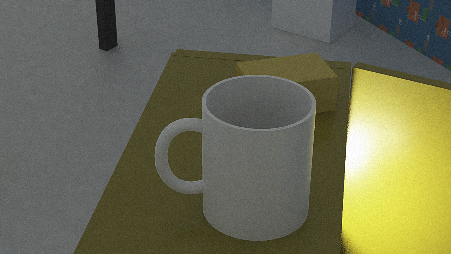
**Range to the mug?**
57.8cm.

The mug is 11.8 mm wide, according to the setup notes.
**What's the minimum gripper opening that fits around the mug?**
It looks closer to 11.8cm, so I'd double-check that 11.8 mm.

